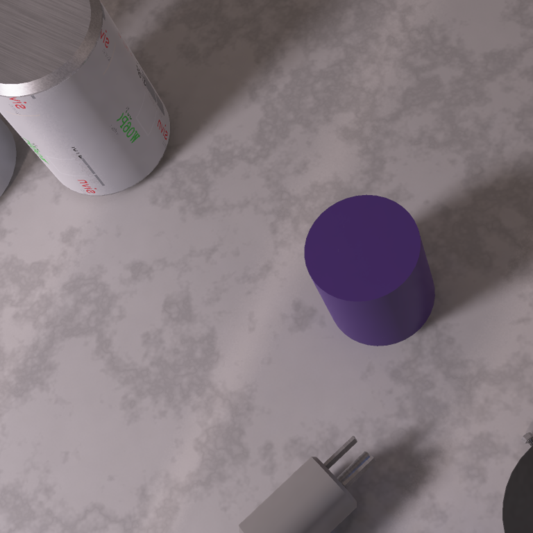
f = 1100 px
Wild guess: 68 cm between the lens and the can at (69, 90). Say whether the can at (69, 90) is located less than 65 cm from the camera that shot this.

Yes

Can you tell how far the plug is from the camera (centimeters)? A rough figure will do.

48 cm

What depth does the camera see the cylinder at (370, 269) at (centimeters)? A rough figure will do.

50 cm

